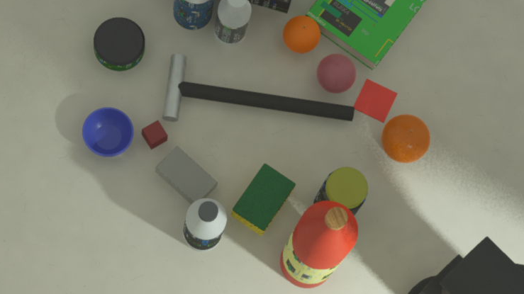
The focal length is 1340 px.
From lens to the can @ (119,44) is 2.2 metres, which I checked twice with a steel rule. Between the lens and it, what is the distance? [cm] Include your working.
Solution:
Depth ≈ 220.0 cm (given)
No estimate is needed, so the answer is 220.0 cm.
